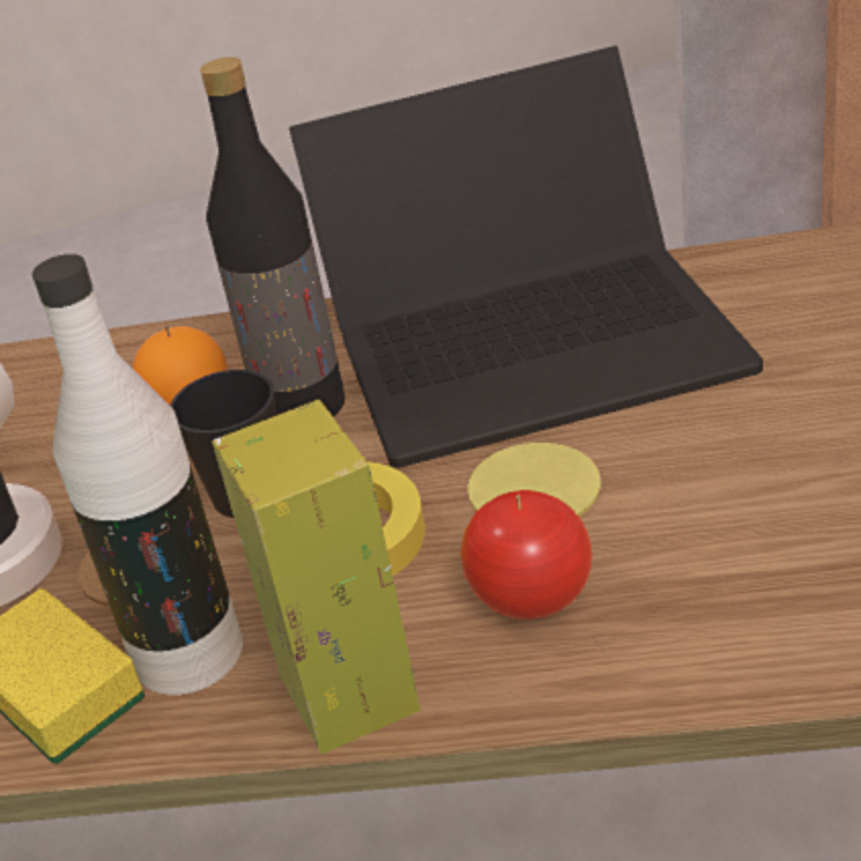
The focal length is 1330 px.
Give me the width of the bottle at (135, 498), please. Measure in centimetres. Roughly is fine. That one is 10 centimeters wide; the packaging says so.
10 centimeters

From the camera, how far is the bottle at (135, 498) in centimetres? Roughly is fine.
~107 centimeters

